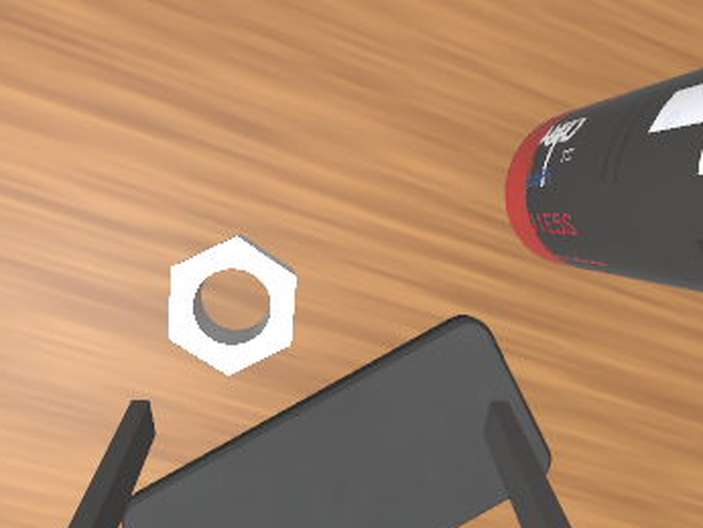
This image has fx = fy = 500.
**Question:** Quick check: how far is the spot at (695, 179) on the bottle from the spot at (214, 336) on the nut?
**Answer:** I'd say 13.2 cm.

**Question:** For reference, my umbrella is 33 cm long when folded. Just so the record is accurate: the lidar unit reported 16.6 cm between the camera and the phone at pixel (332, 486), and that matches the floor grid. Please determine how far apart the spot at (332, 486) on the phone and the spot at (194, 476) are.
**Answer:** Straight line: 4.6 cm.

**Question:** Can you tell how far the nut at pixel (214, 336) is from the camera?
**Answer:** It's 14.8 cm away.

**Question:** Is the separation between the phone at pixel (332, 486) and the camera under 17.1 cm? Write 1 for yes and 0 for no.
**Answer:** 1

